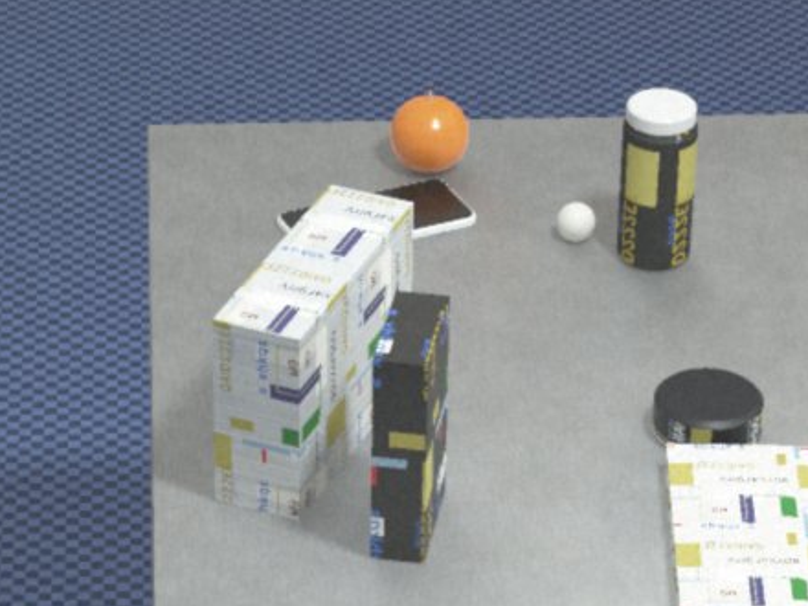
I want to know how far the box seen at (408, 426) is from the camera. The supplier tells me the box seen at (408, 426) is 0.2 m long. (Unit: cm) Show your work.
Actual span ≈ 20.0 cm (your figure)
Opposite edges: (405, 560), (412, 292)
Span in pixels = √((412 − 405)² + (560 − 292)²) = 268 px
Focal length ≈ 3660 px
Depth = focal length × actual span ÷ span in pixels = 3660 × 20.0 ÷ 268 = 273.1 cm
